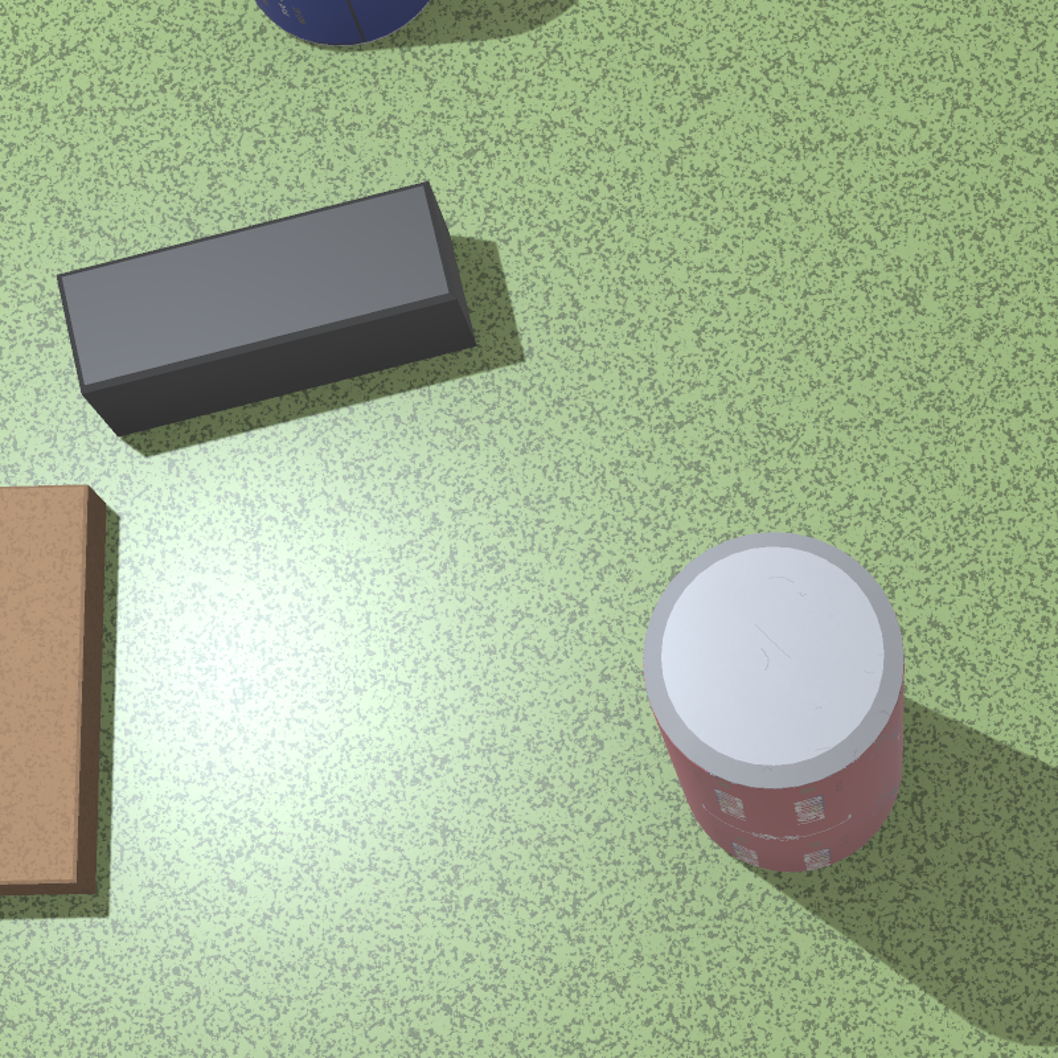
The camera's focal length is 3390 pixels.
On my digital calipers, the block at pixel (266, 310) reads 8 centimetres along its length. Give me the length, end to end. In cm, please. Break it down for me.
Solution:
Actual size = 8.0 cm, as given
Answer: 8.0 cm
